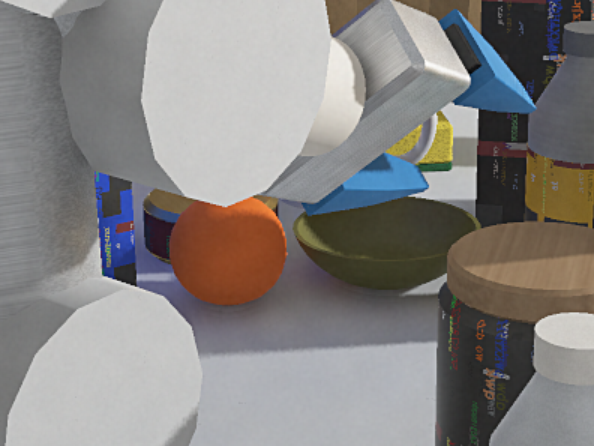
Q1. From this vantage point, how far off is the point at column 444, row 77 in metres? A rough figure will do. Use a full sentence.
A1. The distance between the lens and the point at column 444, row 77 is 0.7 meters.

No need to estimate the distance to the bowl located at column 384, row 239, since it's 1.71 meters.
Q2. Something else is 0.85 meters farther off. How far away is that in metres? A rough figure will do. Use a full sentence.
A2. Going by the figure you gave, it's 2.56 meters.

